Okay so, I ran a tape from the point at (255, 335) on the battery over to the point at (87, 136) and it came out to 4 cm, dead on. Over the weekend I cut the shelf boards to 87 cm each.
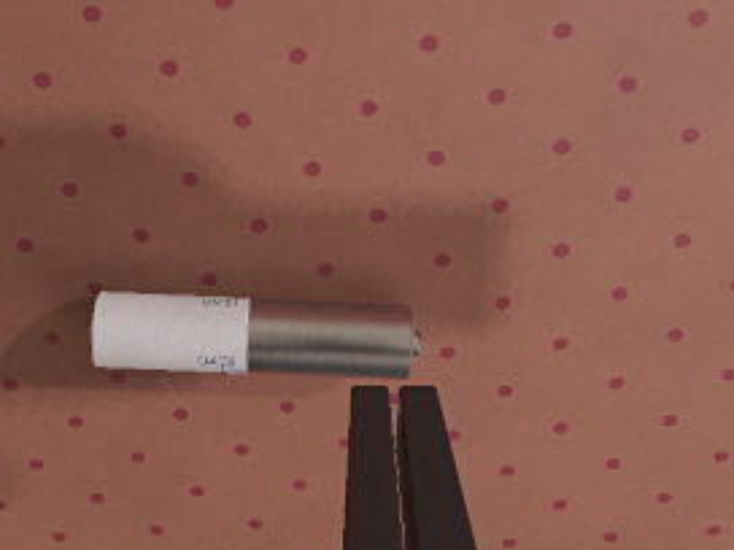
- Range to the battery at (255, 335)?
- About 17.7 cm.
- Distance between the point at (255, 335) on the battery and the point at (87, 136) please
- 4 cm.
